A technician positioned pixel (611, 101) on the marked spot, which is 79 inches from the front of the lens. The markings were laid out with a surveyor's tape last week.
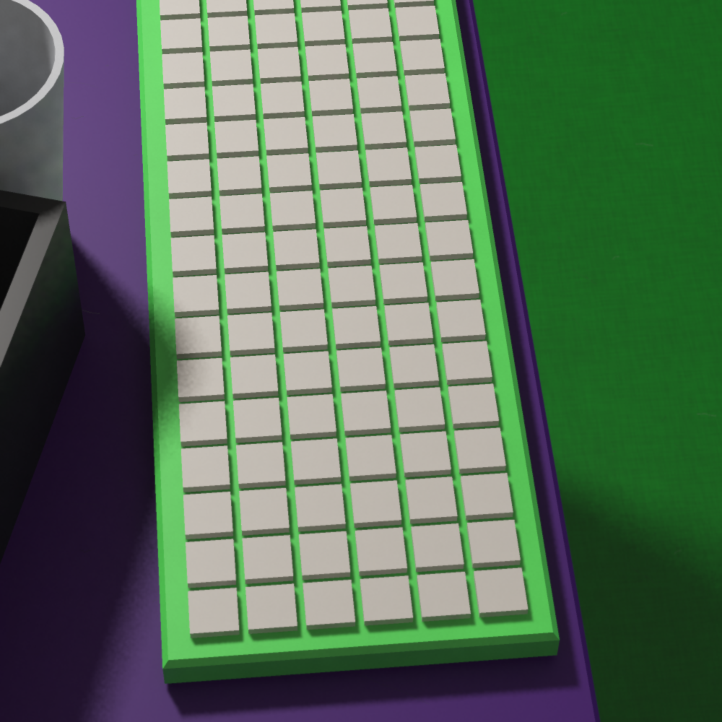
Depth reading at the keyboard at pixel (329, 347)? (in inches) 31 inches
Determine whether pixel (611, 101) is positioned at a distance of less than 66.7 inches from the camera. no
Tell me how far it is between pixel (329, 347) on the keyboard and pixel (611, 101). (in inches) 49.8 inches
